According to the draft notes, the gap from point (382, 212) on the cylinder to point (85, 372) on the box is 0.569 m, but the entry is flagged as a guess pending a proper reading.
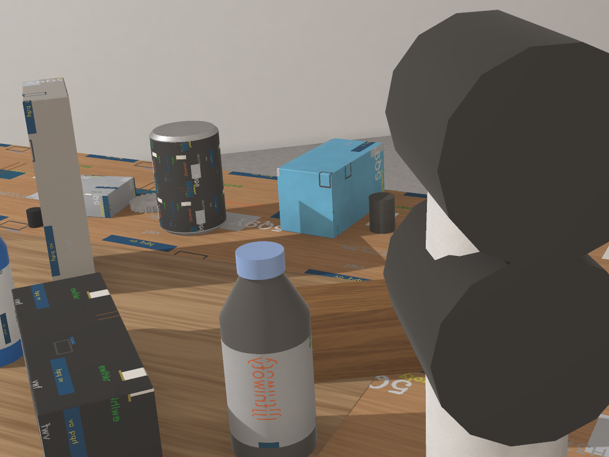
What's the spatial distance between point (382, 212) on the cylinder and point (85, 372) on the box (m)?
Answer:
0.447
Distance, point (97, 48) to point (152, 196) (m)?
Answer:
2.973
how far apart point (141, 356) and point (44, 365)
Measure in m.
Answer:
0.157
